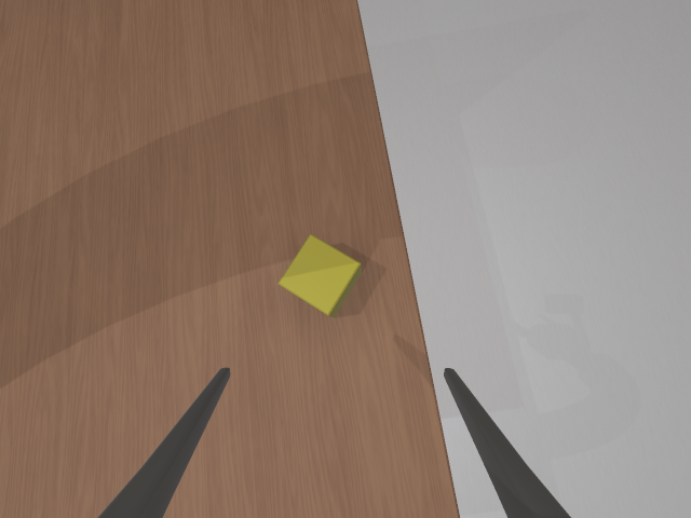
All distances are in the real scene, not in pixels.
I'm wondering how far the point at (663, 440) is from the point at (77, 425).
1543 millimeters.
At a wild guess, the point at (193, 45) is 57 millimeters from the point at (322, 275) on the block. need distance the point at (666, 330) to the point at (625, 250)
301 millimeters.
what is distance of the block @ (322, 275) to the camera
232 millimeters.
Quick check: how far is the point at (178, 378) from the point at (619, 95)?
1823 millimeters.
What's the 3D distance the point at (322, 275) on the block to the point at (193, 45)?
311 millimeters.
